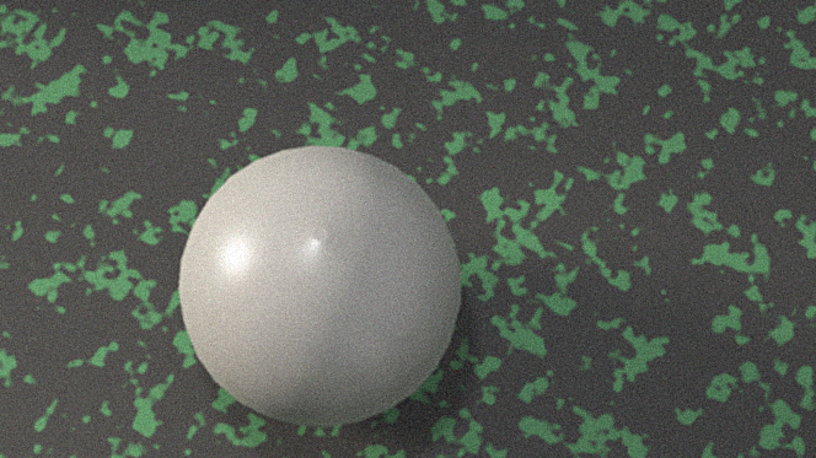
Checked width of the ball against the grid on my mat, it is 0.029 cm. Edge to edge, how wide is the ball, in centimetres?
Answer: It looks closer to 6.9 cm, so I'd double-check that 0.029 cm.
